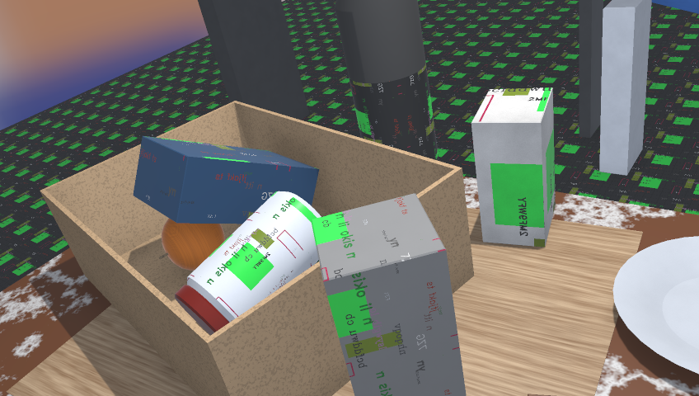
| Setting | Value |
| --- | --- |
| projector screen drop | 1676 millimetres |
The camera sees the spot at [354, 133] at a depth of 3174 millimetres.
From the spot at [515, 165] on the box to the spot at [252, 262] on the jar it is 258 millimetres.
